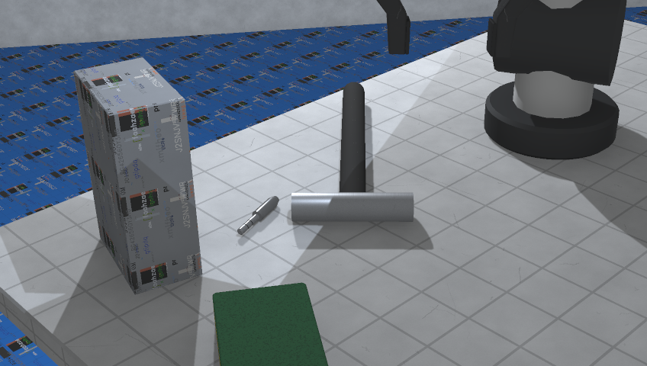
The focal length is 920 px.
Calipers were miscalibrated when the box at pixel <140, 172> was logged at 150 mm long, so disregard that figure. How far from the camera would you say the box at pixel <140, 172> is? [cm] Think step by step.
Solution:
Actual size ≈ 18.7 cm
Edge pixels: (125, 61), (161, 286)
Apparent size = sqrt((161 - 125)^2 + (286 - 61)^2) = 228 px
Depth = focal length * actual size / apparent size = 920 * 18.7 / 228 = 75.5 cm
